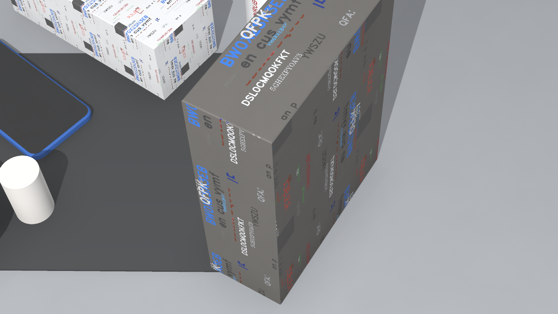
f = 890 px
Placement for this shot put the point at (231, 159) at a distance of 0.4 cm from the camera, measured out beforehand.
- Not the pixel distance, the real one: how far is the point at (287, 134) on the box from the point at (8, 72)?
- 39.6 cm
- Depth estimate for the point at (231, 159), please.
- I think there's been a mix-up: it looks like 56.6 cm, not 0.4 cm.
